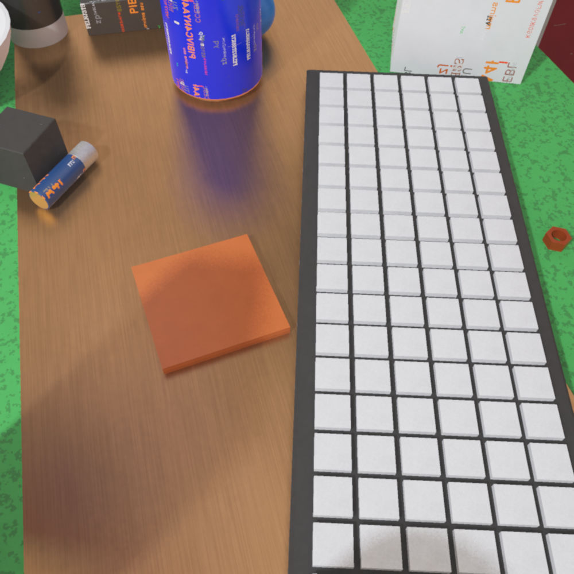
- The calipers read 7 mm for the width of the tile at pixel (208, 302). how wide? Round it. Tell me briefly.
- It looks closer to 7 cm, so I'd double-check that 7 mm.
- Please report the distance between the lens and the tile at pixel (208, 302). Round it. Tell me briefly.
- Approximately 32 cm.
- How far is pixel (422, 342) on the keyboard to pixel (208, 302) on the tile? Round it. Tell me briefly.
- Roughly 11 cm in a straight line.
